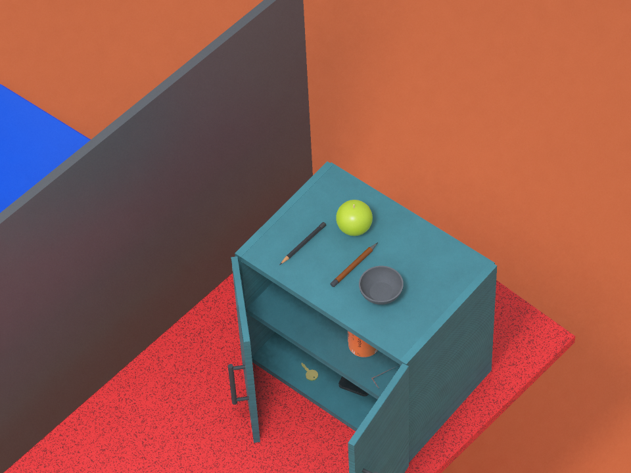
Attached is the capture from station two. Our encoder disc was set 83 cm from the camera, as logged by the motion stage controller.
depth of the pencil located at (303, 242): 467 cm
